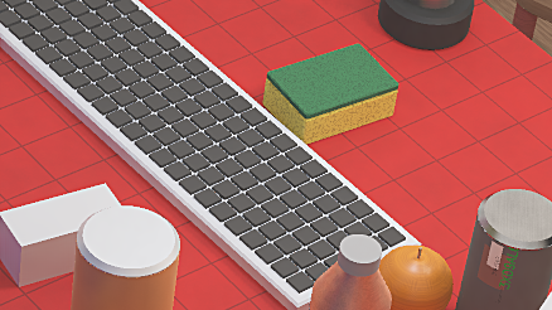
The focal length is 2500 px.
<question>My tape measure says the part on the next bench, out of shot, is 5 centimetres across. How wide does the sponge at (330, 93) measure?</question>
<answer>7 centimetres</answer>
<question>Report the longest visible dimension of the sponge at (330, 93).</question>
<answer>10 centimetres</answer>
